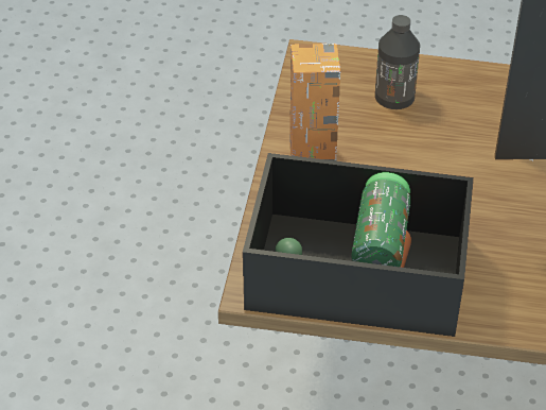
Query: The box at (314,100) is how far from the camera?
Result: 1.87 metres
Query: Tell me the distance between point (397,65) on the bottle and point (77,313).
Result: 0.98 metres
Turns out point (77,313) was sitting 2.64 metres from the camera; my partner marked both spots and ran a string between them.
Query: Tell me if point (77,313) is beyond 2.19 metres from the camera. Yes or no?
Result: Yes
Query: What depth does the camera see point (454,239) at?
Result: 1.86 metres
